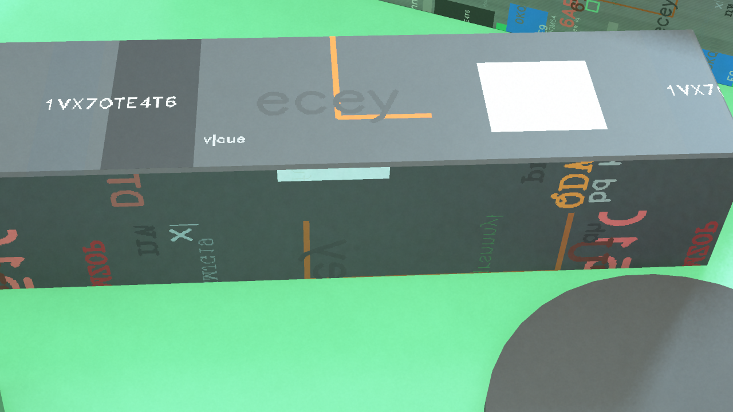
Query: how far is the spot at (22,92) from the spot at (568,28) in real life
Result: 16.2 cm
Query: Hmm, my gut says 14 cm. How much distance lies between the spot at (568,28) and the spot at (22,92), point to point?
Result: 16.2 cm
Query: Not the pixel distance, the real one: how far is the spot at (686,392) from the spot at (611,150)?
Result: 5.6 cm
